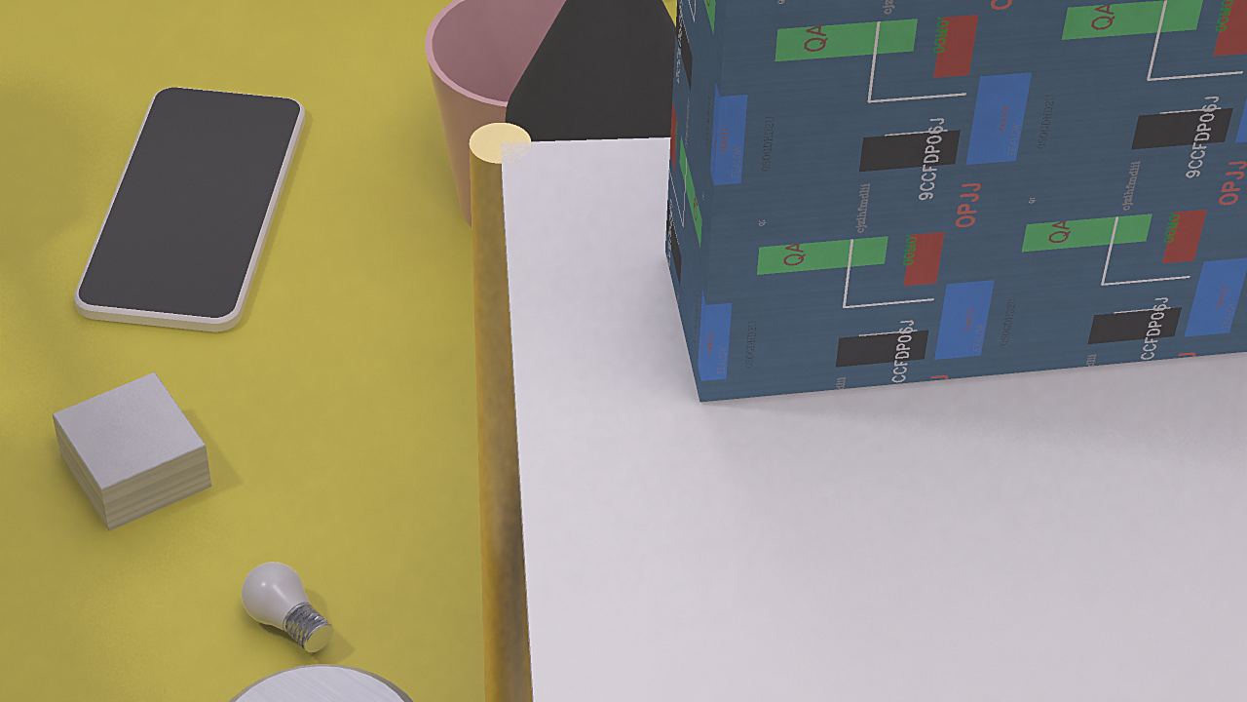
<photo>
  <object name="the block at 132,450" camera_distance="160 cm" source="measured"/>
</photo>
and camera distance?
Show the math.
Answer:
Depth = 160.0 cm (given)
There's nothing to calculate: the depth is 160.0 cm.
